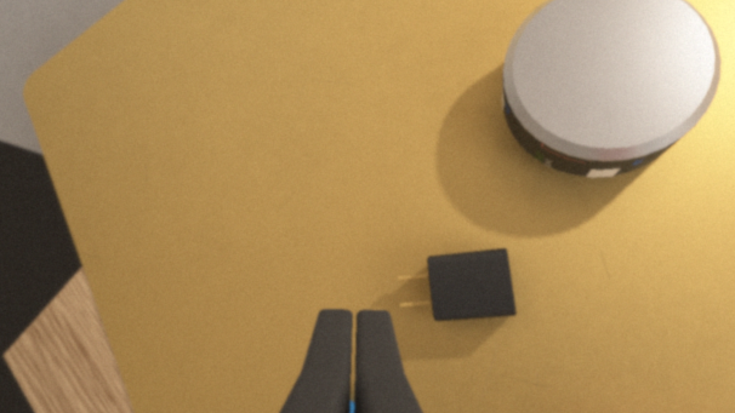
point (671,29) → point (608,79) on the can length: 0.032 m
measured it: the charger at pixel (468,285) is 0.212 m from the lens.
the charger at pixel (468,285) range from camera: 0.212 m
